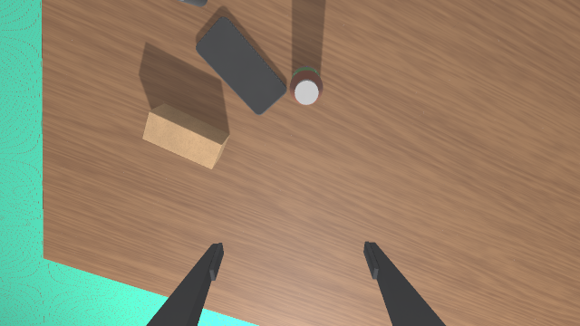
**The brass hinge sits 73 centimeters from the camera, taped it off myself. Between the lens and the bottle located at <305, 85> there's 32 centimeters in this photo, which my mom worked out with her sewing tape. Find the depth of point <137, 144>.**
About 48.1 centimeters

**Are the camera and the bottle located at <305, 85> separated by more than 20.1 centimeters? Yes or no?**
Yes

